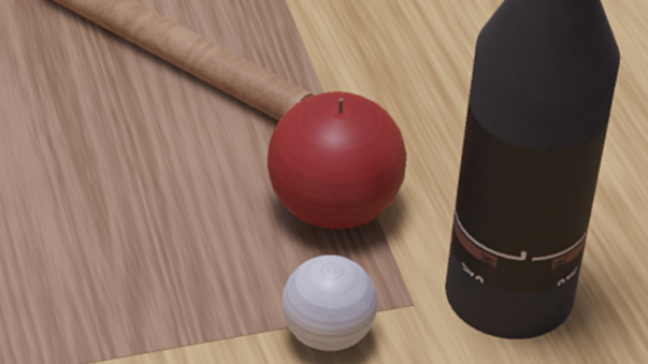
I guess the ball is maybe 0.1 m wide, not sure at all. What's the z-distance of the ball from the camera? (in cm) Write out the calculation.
Real span ≈ 5.3 cm
Edges: (282, 303), (376, 303)
Span in pixels = 376 - 282 = 94 px
Focal length ≈ 2180 px
Depth = focal length · real span / span in pixels = 2180 · 5.3 / 94 = 122.9 cm
